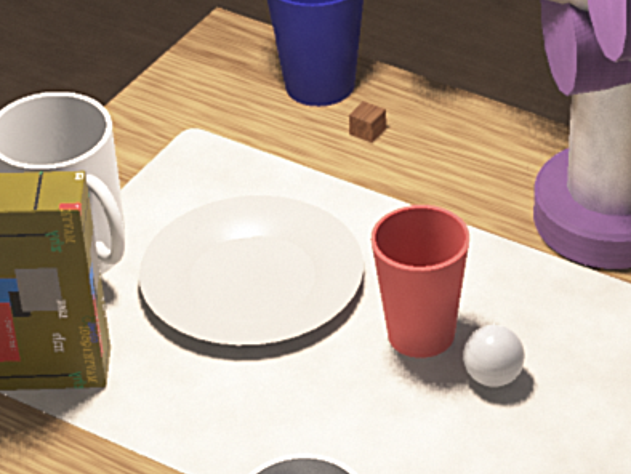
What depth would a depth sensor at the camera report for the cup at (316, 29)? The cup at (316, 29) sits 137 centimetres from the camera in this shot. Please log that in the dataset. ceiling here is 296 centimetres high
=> 137 centimetres.
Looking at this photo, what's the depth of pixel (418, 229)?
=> ~122 centimetres.
